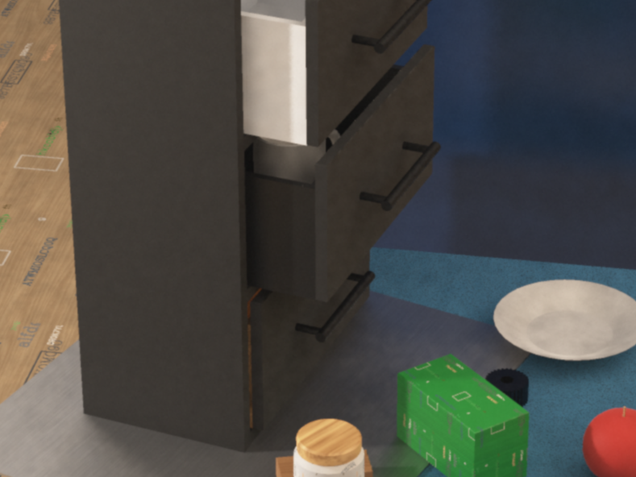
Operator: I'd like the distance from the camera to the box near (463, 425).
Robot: ~2.4 metres
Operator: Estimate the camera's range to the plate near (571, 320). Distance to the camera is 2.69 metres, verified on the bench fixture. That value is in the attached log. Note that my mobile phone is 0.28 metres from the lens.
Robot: 2.69 metres
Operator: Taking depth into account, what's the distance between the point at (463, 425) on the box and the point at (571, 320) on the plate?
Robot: ~0.34 metres
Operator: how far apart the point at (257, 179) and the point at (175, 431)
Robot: ~0.3 metres
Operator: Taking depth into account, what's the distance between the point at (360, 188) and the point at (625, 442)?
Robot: ~0.35 metres
